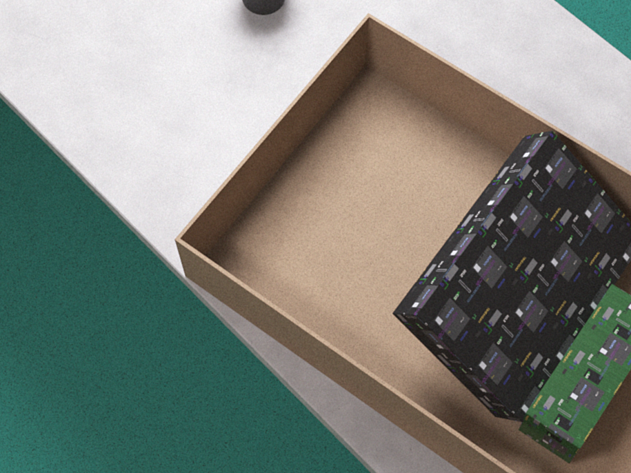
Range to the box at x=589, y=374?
1.28 m
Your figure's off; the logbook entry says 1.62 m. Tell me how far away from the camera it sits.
1.62 m
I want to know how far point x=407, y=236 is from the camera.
1.81 m
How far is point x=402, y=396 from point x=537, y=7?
0.83 m
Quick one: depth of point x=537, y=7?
2 m
